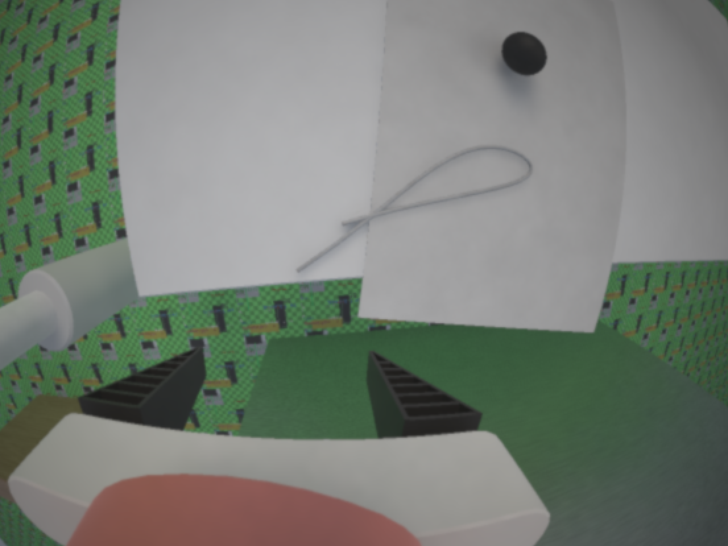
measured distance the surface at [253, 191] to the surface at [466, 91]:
193 mm
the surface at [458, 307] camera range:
284 mm
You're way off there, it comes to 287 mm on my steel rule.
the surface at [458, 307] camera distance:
287 mm
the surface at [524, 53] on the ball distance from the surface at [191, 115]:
272 mm
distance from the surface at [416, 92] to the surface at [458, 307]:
186 mm
